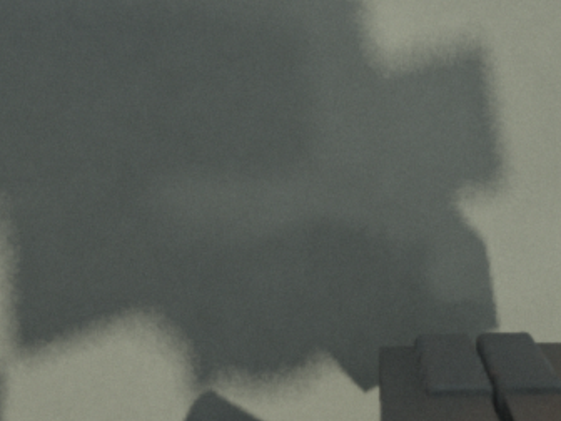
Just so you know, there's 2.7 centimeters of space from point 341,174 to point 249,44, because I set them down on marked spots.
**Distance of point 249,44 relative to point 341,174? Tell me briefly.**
In the real scene, point 341,174 and point 249,44 are separated by 2.7 centimeters, point to point.

